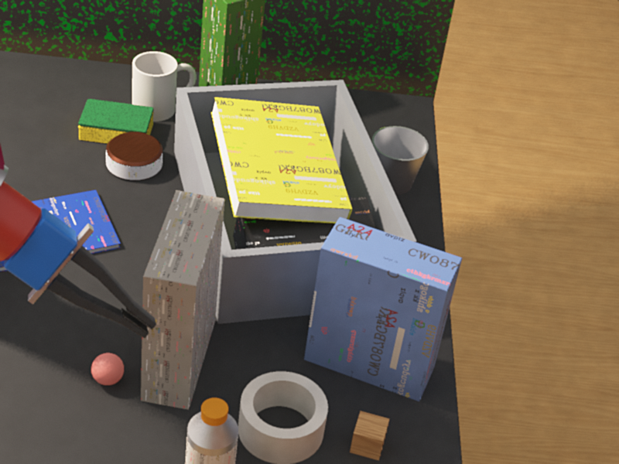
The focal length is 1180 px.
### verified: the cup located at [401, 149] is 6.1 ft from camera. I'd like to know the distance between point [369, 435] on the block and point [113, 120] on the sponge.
2.3 ft

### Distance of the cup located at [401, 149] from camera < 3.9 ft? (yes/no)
No

